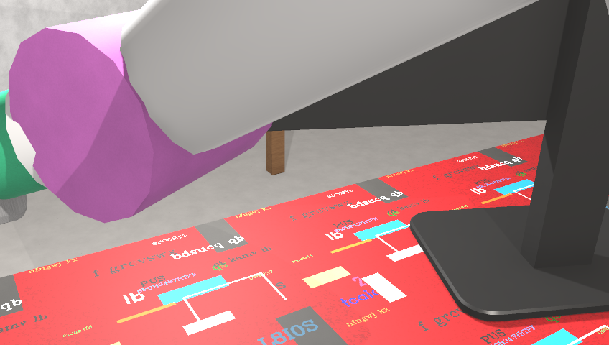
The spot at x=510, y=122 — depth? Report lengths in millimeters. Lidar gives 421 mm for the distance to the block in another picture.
2848 mm or so.
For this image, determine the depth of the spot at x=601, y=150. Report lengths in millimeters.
481 mm, roughly.
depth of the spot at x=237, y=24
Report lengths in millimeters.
Its depth is about 206 mm.
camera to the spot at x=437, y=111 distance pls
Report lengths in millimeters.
473 mm or so.
